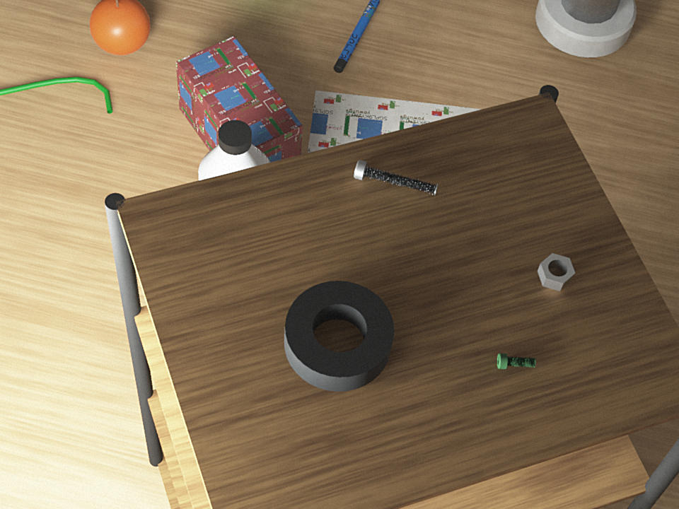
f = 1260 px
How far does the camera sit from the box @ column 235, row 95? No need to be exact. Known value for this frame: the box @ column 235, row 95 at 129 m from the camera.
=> It looks closer to 129 centimeters, so I'd double-check that 129 m.
